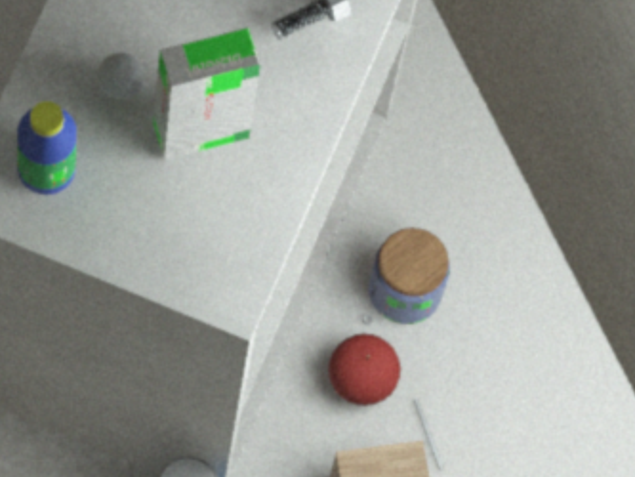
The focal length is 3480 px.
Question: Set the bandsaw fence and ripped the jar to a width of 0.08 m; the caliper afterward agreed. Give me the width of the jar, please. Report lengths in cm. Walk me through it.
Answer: Physical span = 8.0 cm, as given
Answer: 8.0 cm
